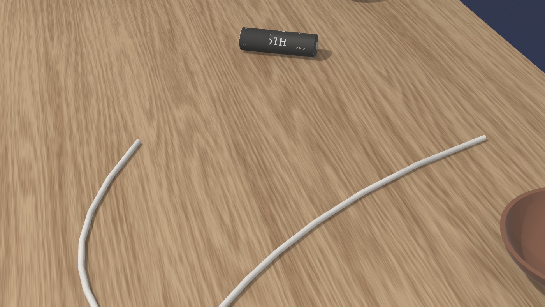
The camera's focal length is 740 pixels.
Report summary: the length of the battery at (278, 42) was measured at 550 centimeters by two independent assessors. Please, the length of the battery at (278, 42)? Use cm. That 550 centimeters doesn't fit this picture. I'd estimate 7.3 centimeters.
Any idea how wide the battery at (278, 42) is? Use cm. Around 2 centimeters.
